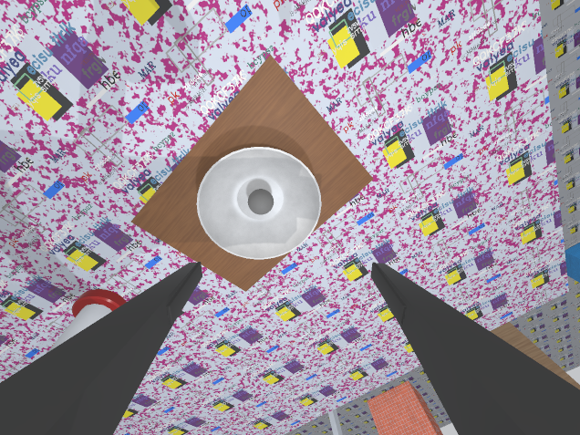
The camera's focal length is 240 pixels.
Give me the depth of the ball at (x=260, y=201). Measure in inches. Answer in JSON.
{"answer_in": 14.7}
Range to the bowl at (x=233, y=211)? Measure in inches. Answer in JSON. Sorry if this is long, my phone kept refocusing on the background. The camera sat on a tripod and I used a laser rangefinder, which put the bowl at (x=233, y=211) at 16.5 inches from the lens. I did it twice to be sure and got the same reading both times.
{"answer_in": 16.5}
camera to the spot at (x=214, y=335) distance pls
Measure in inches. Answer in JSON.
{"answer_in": 22.3}
